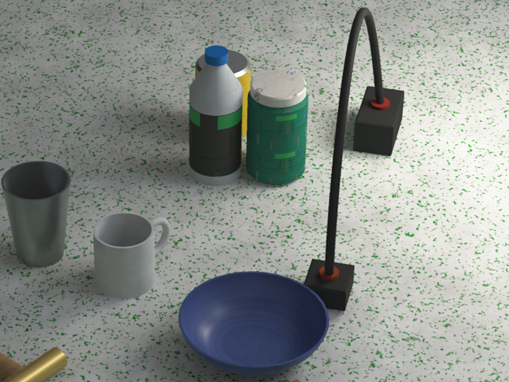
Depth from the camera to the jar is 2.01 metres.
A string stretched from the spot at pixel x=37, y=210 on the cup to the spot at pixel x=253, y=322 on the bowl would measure 0.26 metres.
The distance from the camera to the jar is 2.01 metres.
